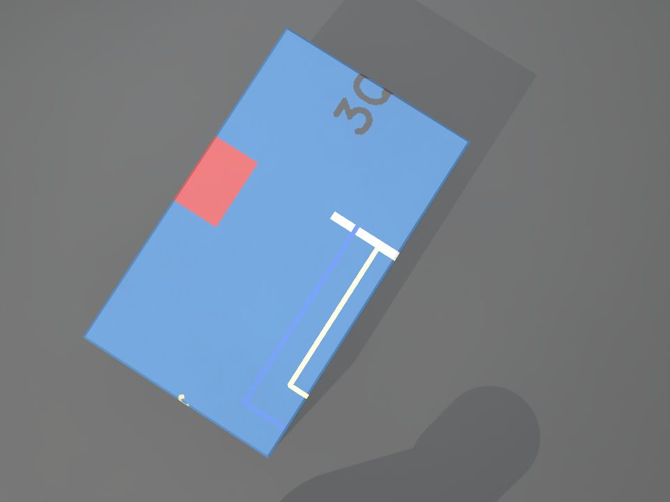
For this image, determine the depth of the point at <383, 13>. Roughly 37.6 centimeters.
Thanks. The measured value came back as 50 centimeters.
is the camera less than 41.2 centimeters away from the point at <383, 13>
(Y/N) N.
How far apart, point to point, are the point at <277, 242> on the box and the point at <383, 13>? Roughly 14 centimeters.
